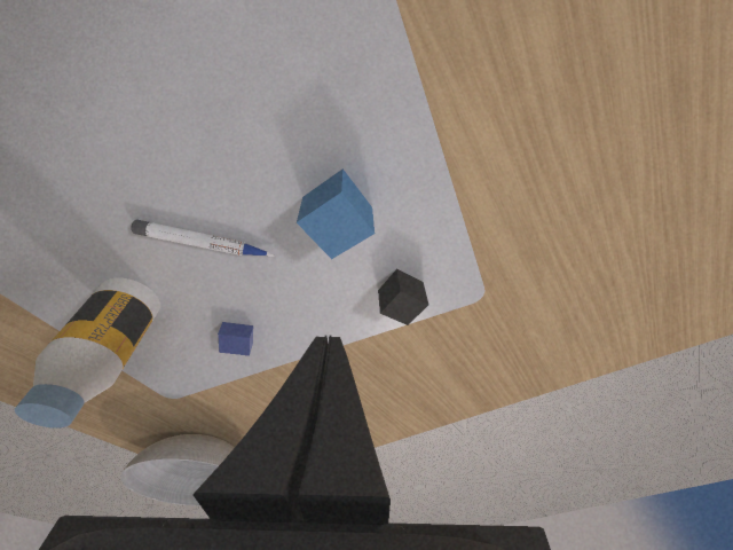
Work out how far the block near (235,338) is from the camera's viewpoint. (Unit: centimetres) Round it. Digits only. 31
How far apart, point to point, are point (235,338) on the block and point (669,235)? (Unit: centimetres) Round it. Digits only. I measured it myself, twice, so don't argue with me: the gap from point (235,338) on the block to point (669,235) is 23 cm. 23
